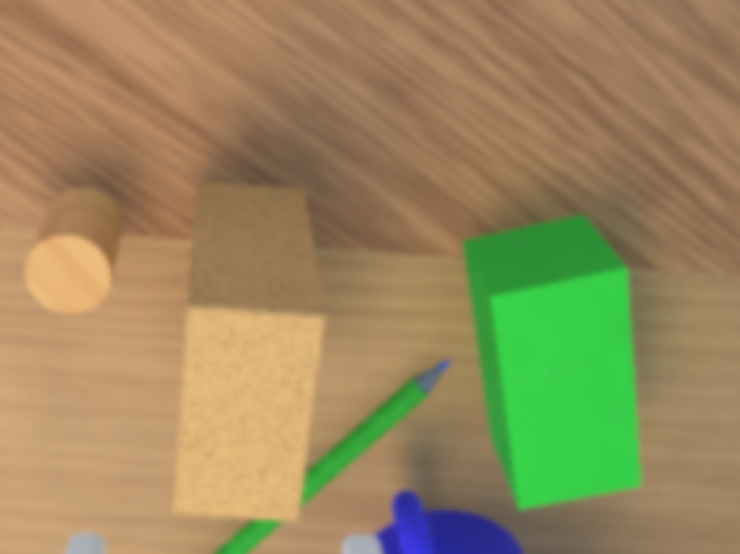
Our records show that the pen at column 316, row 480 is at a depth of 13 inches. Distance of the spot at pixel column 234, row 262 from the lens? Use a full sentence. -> Relative to the camera, the spot at pixel column 234, row 262 sits at a depth of 9.7 inches.
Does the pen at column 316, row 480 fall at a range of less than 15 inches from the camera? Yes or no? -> Yes
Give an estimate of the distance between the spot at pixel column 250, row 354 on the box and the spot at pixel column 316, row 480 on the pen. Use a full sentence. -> Between the spot at pixel column 250, row 354 on the box and the spot at pixel column 316, row 480 on the pen, the distance is 4.4 inches.
